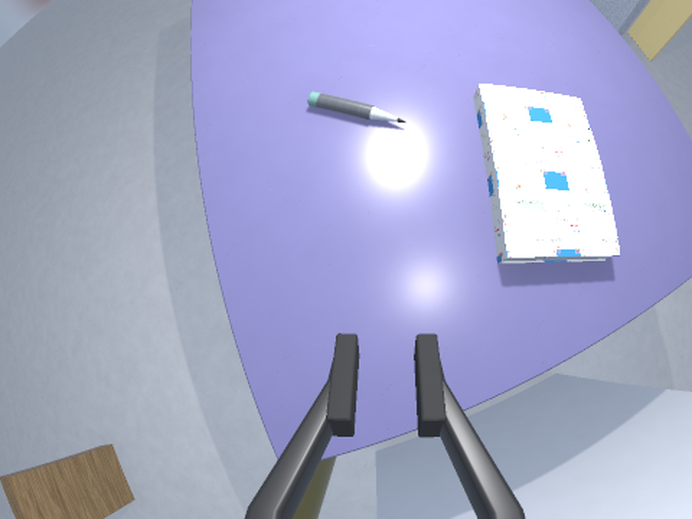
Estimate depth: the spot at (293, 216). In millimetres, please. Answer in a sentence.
I'd say 340 millimeters.
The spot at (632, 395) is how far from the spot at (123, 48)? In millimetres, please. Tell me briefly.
3094 millimeters or so.
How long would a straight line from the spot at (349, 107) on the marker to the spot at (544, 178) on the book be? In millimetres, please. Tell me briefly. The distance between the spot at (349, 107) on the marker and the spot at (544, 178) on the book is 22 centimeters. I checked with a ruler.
220 millimeters
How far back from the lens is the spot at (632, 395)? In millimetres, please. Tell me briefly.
Depth: 595 millimeters.
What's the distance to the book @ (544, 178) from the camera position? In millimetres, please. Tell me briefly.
300 millimeters.
